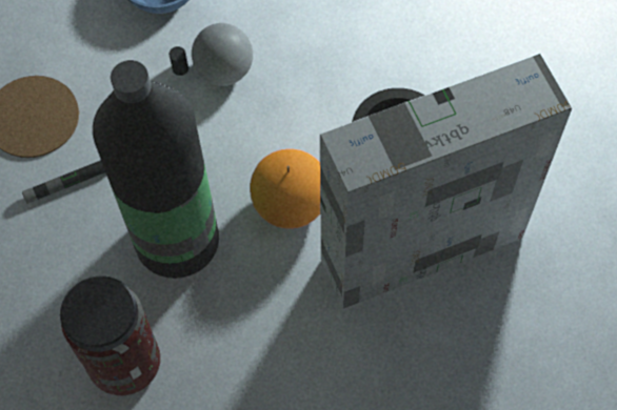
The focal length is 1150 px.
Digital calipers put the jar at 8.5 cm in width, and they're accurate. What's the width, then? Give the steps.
Actual size ≈ 8.5 cm, as given
No estimate is needed, so the answer is 8.5 cm.
